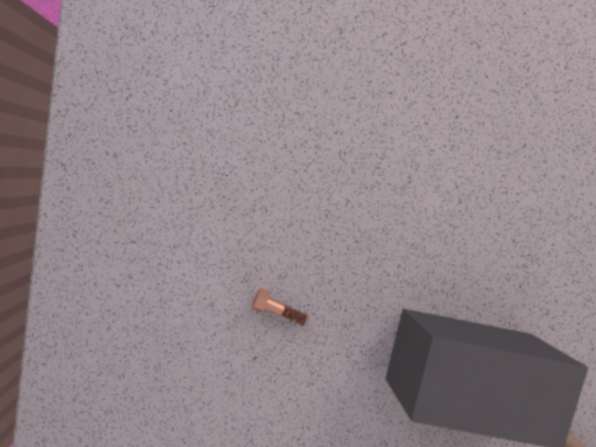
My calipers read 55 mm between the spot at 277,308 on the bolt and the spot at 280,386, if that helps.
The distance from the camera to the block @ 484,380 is 258 mm.
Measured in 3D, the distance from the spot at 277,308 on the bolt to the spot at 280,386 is 55 mm.
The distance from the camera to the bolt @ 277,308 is 290 mm.
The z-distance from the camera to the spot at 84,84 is 278 mm.
